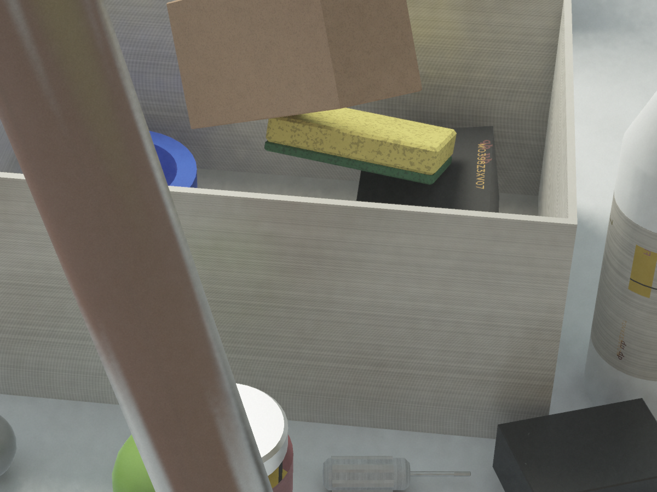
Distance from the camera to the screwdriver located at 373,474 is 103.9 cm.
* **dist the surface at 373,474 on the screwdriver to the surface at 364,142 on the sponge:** 23.8 cm
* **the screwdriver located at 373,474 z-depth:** 103.9 cm
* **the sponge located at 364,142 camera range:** 113.6 cm
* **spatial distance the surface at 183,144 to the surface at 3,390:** 28.9 cm
